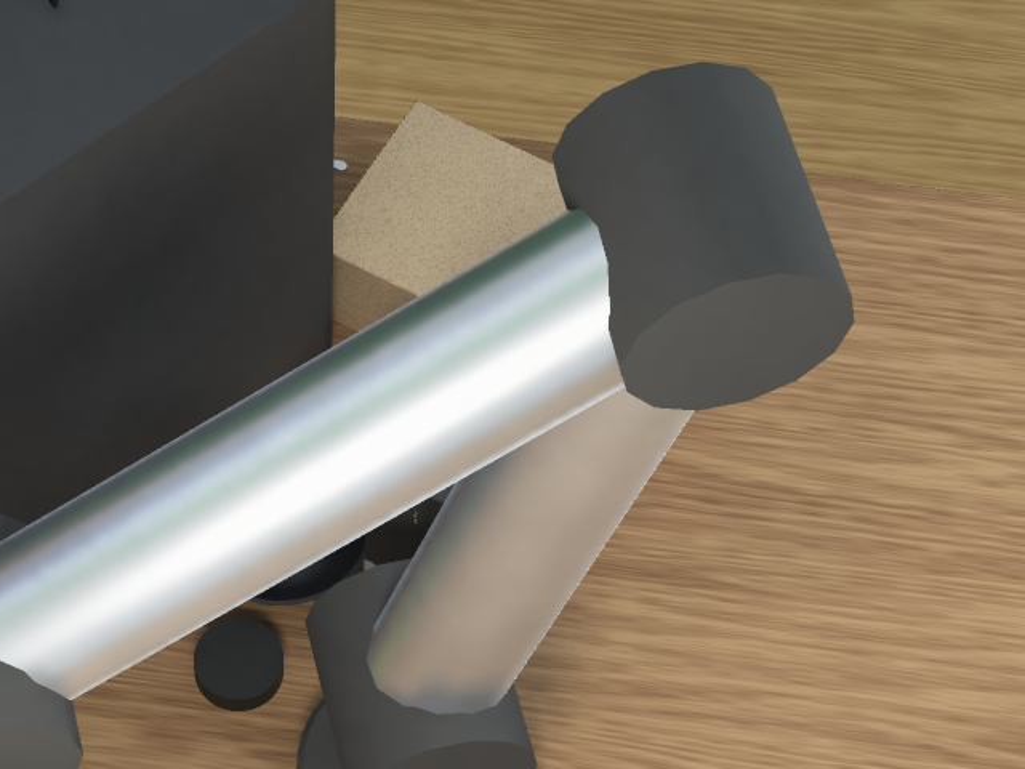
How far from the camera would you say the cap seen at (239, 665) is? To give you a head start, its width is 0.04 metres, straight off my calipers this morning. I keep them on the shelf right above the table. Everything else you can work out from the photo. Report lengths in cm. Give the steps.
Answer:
True span = 4.0 cm (from the question)
Edges: (194, 664), (282, 664)
Span in pixels = 282 - 194 = 88 px
Focal length ≈ 2940 px
Distance from the camera = focal length * true span / span in pixels = 2940 * 4.0 / 88 = 133.6 cm
